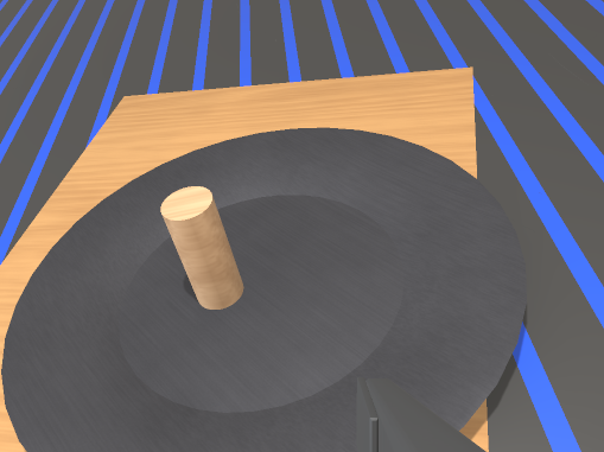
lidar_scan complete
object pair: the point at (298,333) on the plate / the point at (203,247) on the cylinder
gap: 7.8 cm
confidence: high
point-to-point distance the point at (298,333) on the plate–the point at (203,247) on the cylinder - 7.8 cm.
